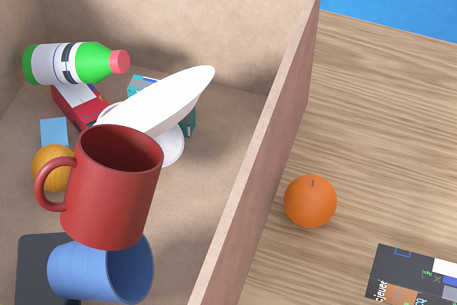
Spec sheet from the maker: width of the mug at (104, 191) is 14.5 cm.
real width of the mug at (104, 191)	14.5 cm.
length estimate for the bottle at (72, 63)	18.7 cm.
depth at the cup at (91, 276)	128.2 cm.
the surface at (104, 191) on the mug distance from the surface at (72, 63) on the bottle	44.5 cm.
